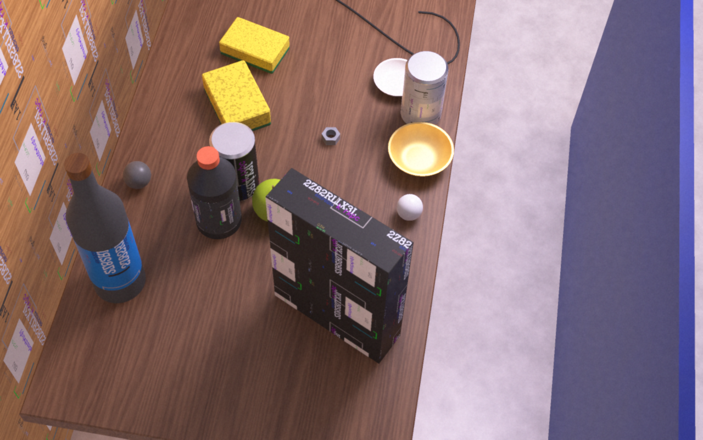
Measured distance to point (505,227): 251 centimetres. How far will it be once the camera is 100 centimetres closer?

151 centimetres

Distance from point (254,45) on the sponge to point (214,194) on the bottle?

36 centimetres

